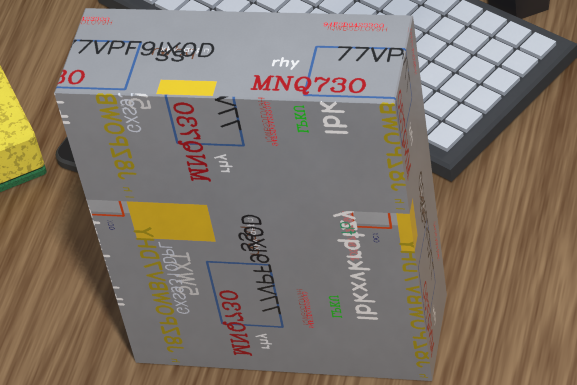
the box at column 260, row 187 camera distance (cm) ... 102.4
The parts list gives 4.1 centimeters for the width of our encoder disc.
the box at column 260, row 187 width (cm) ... 18.7
